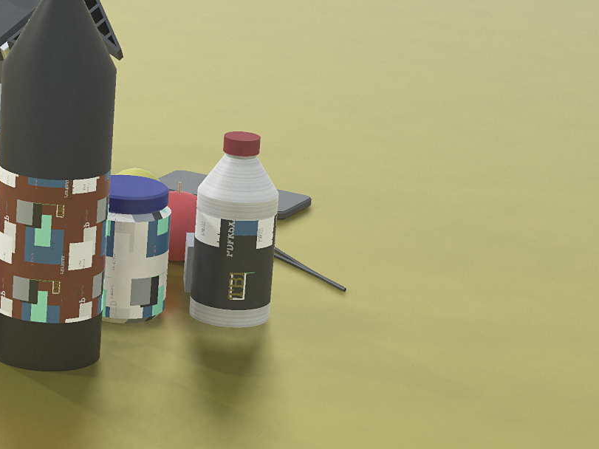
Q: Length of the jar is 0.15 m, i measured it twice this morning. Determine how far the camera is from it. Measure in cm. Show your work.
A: Real span: about 15.0 cm, as given
Opposite edges: (133, 322), (141, 177)
Span in pixels = sqrt((141 - 133)^2 + (322 - 177)^2) = 145 px
Focal length: about 2680 px
Depth = focal length * real span / span in pixels = 2680 * 15.0 / 145 = 277.2 cm
